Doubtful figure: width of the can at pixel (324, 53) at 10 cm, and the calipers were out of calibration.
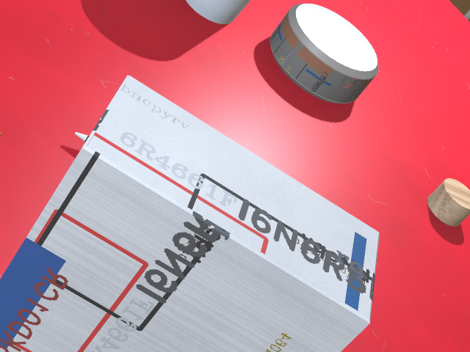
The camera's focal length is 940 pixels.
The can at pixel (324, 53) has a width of 8 cm.
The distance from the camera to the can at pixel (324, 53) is 70 cm.
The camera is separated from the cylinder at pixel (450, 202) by 68 cm.
